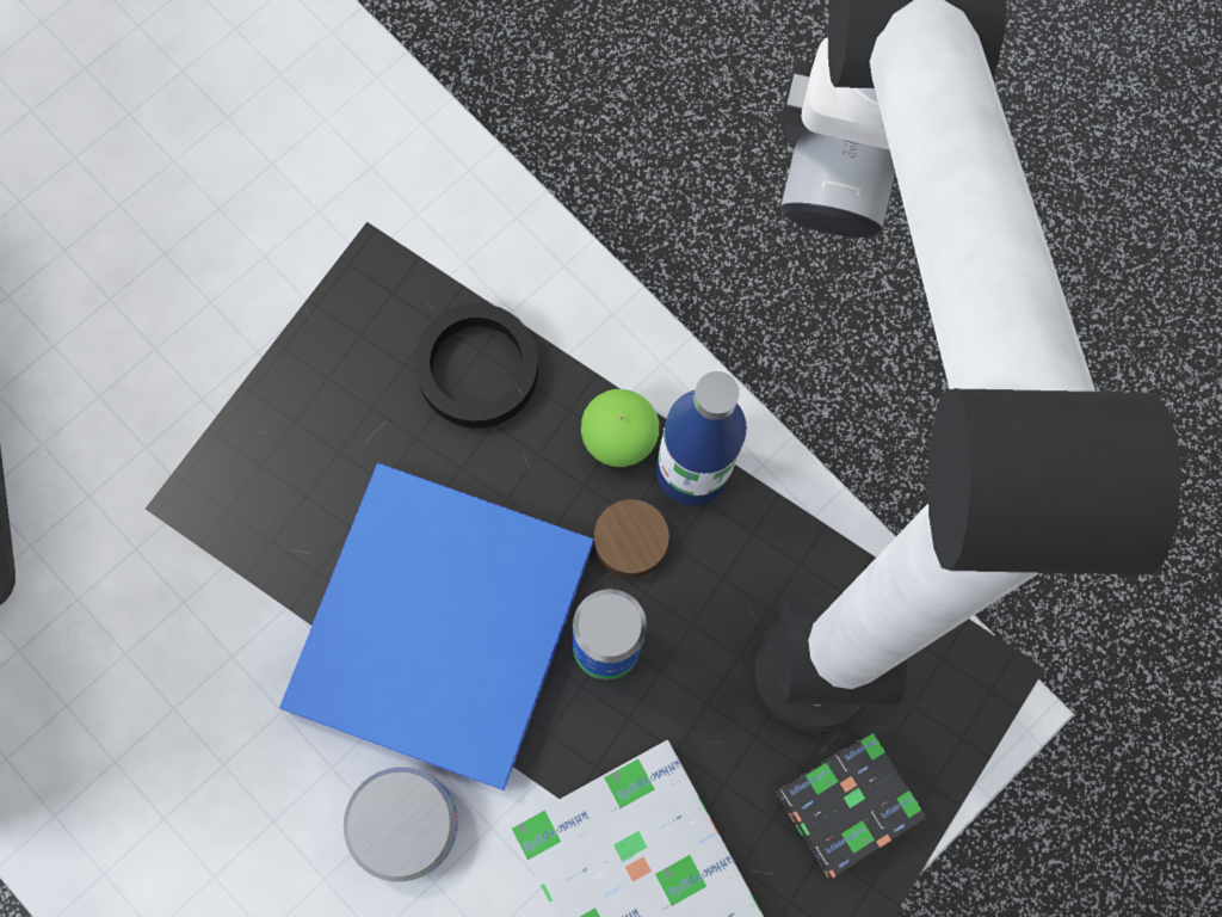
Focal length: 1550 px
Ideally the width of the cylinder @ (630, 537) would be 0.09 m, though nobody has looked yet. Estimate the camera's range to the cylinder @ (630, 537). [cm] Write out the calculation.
Physical size ≈ 5.8 cm
Opposite edges: (594, 538), (667, 538)
Size in the image = 667 − 594 = 73 px
Depth = focal length × physical size ÷ size in the image = 1550 × 5.8 ÷ 73 = 123.2 cm
